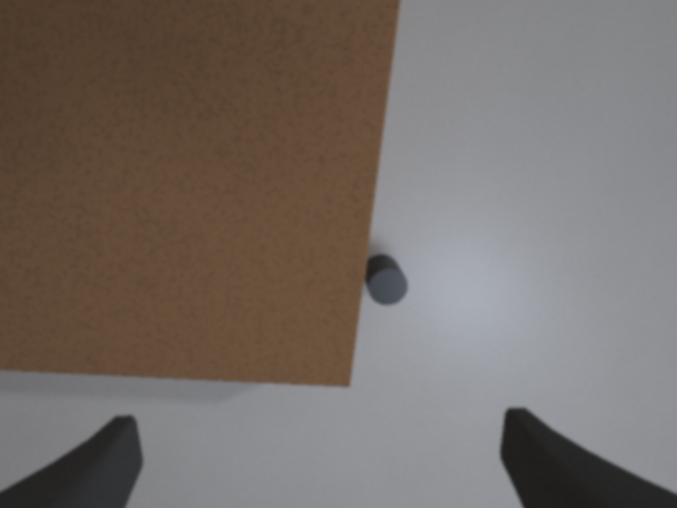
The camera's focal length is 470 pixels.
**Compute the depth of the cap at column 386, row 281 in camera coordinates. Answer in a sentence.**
The cap at column 386, row 281 has a depth from the camera of 19.4 cm.

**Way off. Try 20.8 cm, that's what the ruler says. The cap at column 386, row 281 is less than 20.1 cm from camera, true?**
no

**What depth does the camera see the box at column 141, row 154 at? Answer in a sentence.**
The range from the camera to the box at column 141, row 154 is 16.9 cm.

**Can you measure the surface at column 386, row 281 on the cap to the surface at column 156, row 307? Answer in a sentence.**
A string stretched from the surface at column 386, row 281 on the cap to the surface at column 156, row 307 would measure 9.7 cm.

